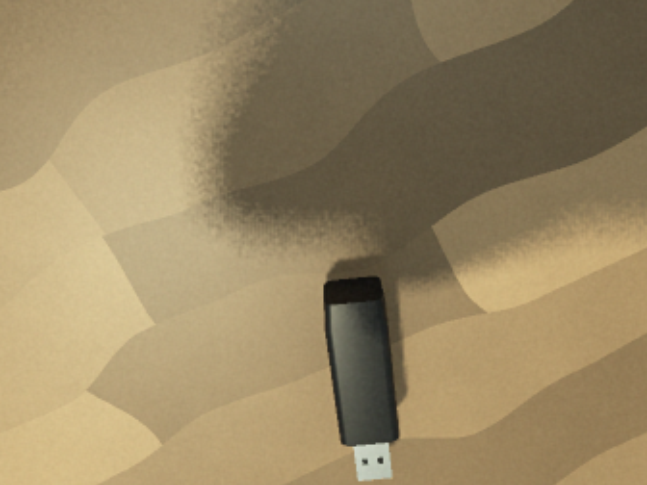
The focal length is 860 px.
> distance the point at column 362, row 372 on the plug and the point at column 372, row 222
Around 3.2 cm.
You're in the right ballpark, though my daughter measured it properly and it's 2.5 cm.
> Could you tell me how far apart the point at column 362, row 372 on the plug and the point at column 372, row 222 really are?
2.5 cm.
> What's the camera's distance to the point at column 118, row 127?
Around 13.3 cm.
